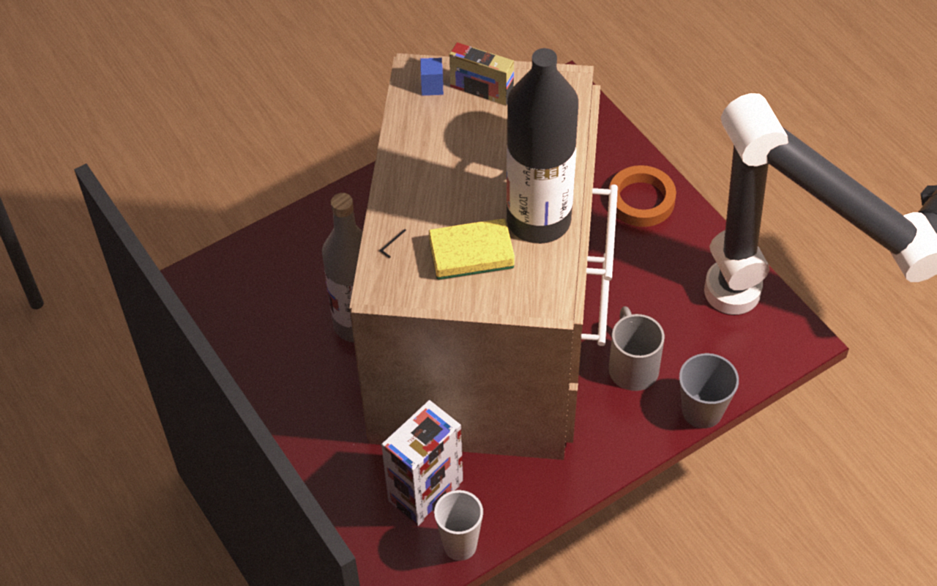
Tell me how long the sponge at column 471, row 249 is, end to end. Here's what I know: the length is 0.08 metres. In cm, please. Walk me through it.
Physical span ≈ 8.0 cm (as stated)
There's nothing to calculate: the length is 8.0 cm.
